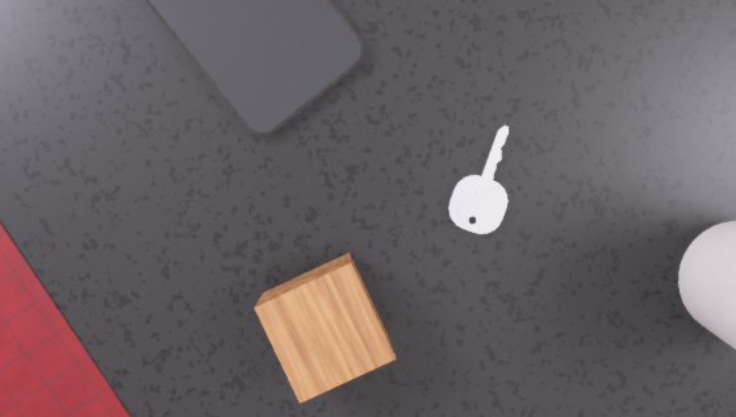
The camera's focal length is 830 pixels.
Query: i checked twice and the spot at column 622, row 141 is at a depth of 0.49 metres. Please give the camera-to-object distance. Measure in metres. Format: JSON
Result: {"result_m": 0.49}
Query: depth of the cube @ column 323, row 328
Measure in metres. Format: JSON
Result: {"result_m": 0.431}
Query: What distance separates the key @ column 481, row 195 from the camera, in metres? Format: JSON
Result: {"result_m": 0.484}
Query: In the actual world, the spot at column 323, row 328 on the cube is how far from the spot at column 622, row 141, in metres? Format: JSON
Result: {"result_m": 0.206}
